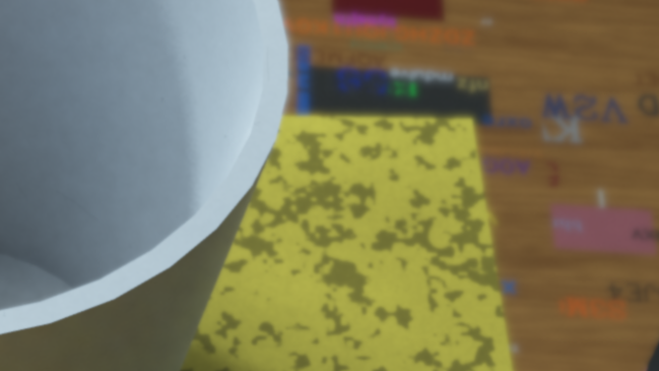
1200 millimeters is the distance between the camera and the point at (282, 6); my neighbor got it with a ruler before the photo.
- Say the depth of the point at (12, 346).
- That's 192 millimeters.
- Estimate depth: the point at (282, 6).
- You said it's 1200 millimeters.
